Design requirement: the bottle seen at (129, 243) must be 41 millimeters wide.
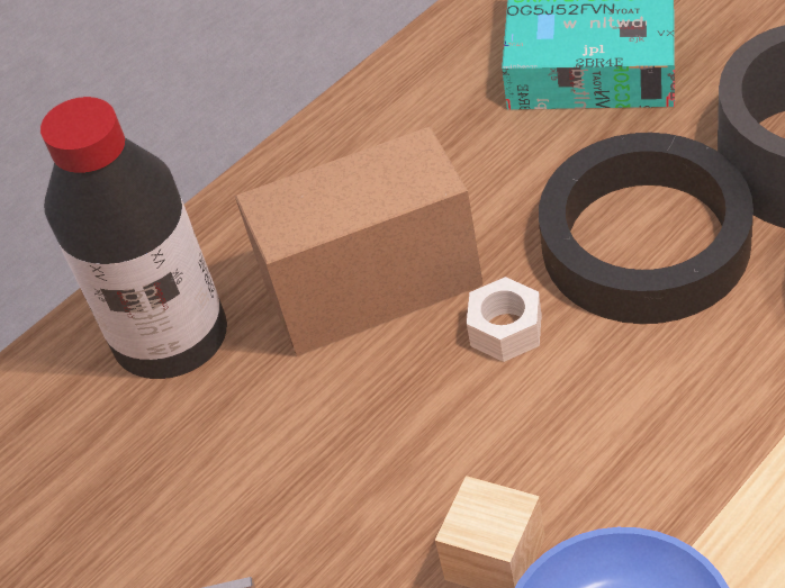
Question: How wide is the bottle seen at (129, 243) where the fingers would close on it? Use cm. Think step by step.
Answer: Distance from the camera ≈ 65.9 cm
Edges: (69, 264), (185, 209)
Span in pixels = √((185 − 69)² + (264 − 209)²) = 128 px
Focal length ≈ 1560 px
Real span = distance from the camera × span in pixels / focal length = 65.9 × 128 / 1560 = 5.4 cm
